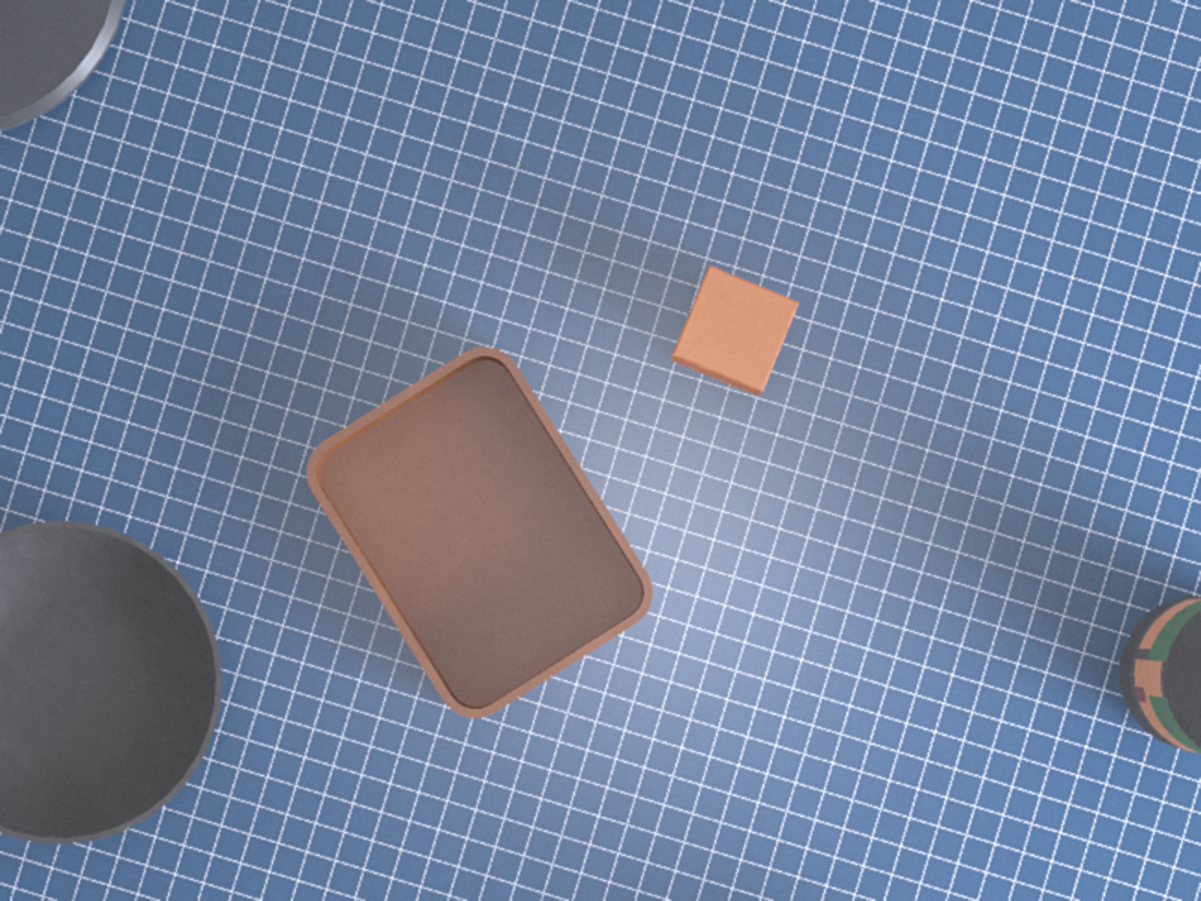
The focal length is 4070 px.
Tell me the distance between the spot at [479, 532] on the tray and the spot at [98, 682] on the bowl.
20 cm.
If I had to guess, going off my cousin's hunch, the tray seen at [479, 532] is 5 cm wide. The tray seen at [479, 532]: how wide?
11 cm.
